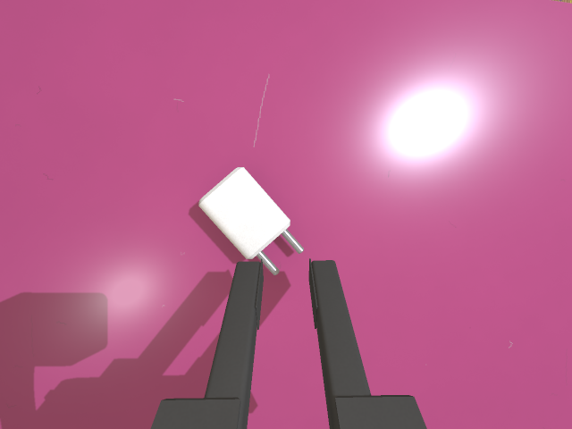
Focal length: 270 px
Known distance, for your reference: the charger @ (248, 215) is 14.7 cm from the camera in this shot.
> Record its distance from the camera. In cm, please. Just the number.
14.7
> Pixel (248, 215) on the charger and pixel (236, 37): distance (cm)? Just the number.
10.8
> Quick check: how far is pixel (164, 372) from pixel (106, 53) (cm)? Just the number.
19.3
